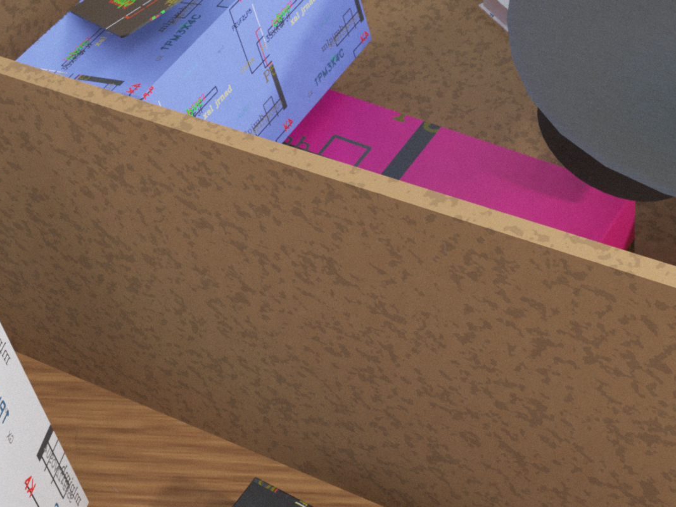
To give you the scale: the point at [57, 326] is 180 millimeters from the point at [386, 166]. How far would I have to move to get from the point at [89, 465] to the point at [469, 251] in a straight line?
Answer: 287 millimeters
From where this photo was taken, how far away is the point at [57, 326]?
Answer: 707 millimeters
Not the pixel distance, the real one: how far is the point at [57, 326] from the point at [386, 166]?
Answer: 180 millimeters
